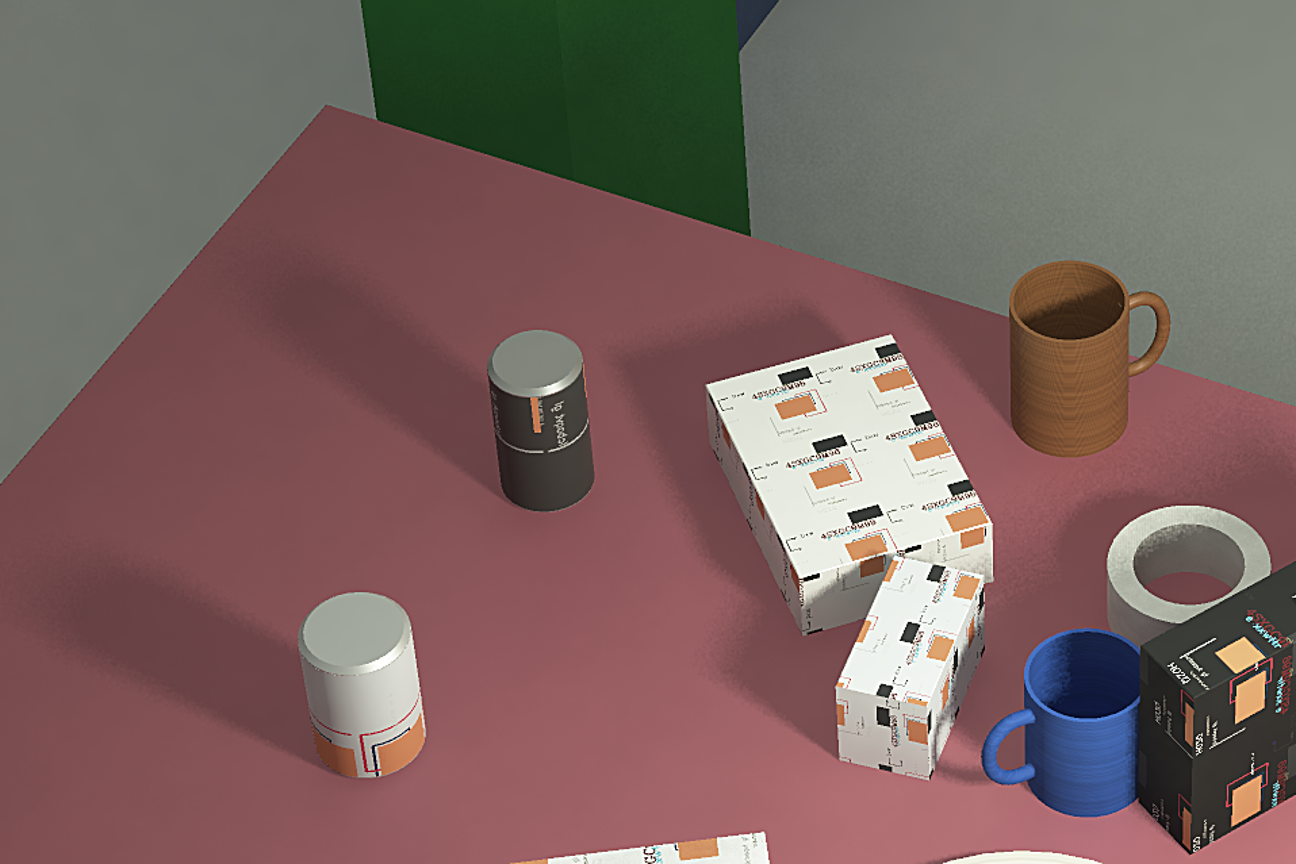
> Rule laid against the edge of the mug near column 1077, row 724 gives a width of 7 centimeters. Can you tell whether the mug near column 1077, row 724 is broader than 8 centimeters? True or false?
False.
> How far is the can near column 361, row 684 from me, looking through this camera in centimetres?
Approximately 237 centimeters.
